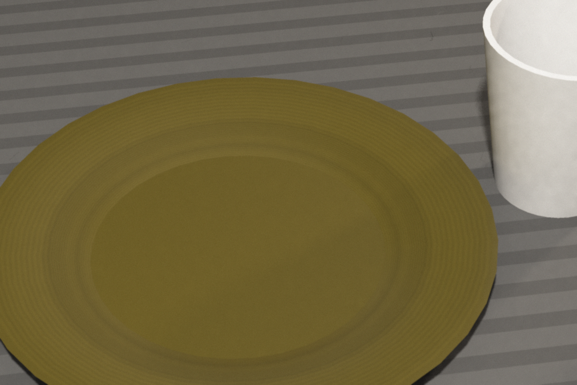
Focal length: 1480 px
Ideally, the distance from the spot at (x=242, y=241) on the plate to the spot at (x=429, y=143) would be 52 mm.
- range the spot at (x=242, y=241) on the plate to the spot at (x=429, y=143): 101 mm
